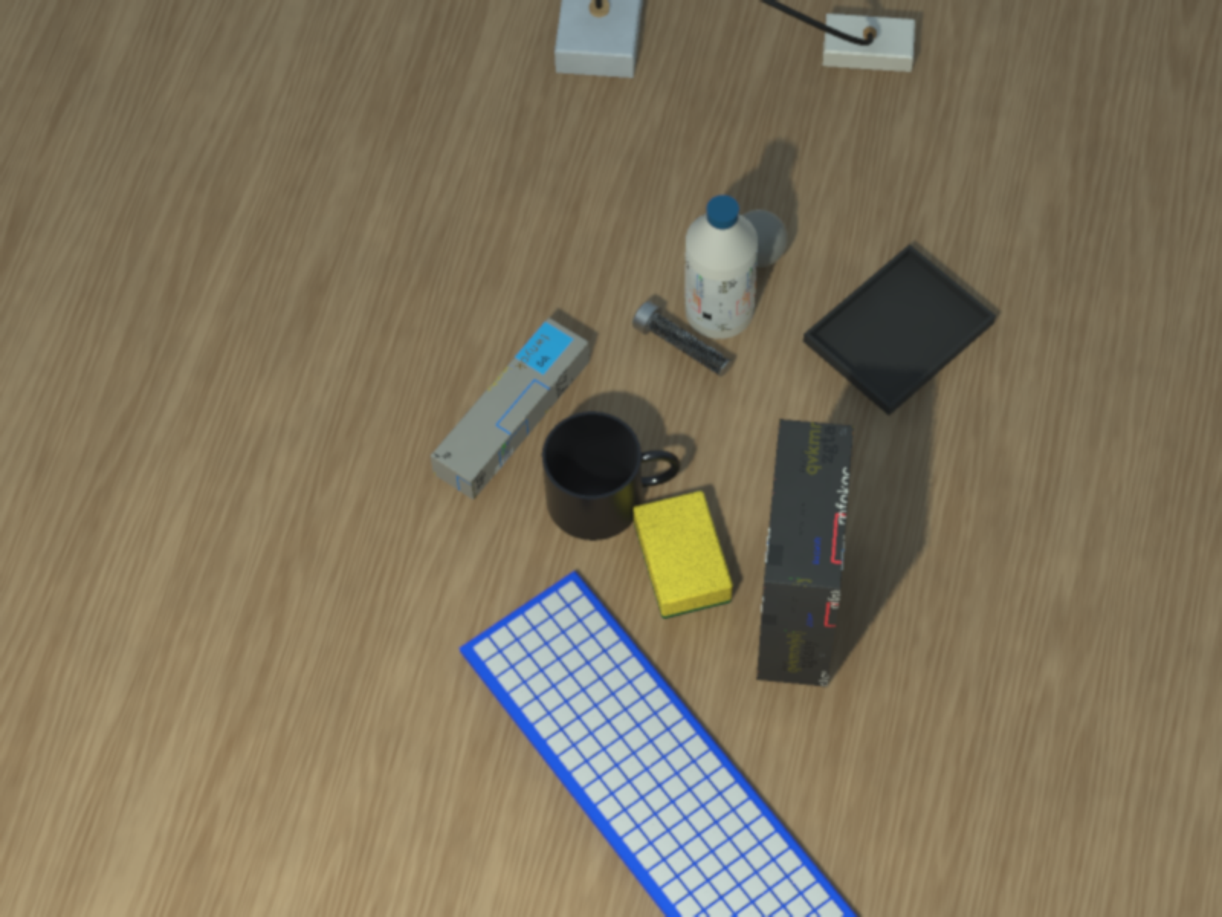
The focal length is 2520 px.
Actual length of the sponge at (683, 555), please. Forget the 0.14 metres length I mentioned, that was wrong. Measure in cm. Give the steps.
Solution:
Depth ~ 231.8 cm
Opposite edges: (666, 499), (699, 608)
Size in the image = sqrt((699 - 666)**2 + (608 - 499)**2) = 114 px
True size = depth * size in the image / focal length = 231.8 * 114 / 2520 = 10.5 cm
